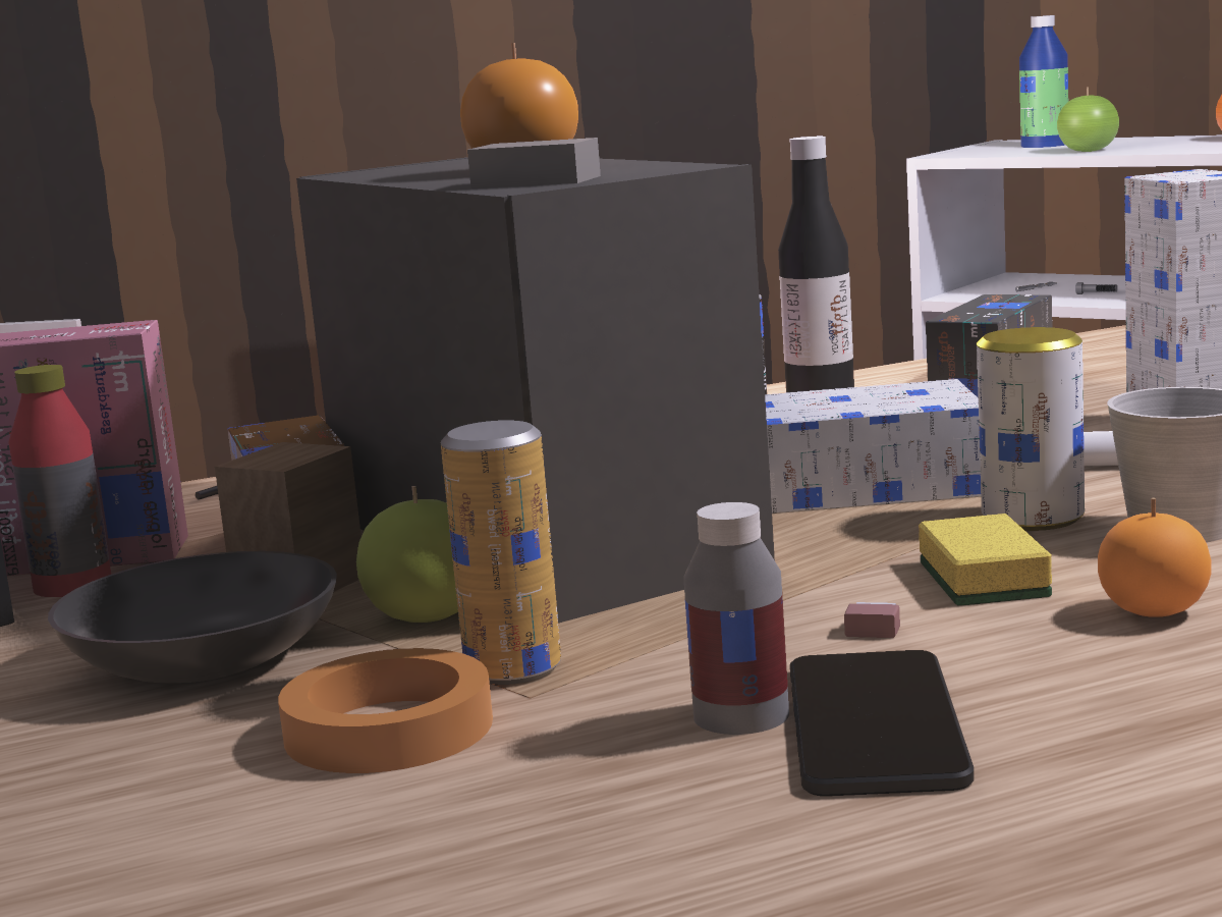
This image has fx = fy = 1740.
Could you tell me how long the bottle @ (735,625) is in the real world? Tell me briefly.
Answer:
The overall length of the bottle @ (735,625) works out to 0.112 meters.
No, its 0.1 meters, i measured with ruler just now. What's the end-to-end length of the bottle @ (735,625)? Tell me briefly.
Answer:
The overall length of the bottle @ (735,625) works out to 0.1 meters.
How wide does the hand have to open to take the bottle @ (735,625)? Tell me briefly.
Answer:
Measured across, the bottle @ (735,625) comes to 0.042 meters.
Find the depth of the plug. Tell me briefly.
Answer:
The range from the camera to the plug is 0.852 meters.
